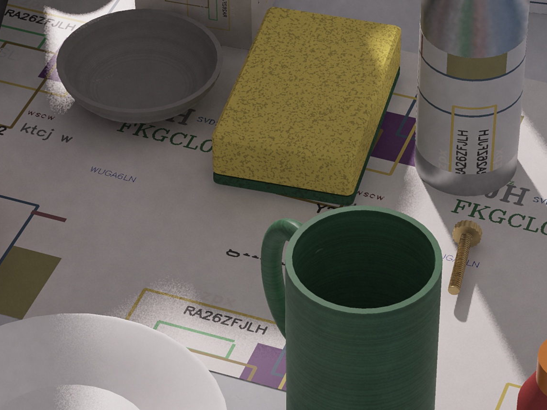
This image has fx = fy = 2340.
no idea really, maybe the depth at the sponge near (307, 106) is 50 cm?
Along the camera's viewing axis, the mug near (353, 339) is 98 cm out.
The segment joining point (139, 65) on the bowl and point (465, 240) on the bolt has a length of 22 cm.
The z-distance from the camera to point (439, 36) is 113 cm.
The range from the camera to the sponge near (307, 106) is 120 cm.
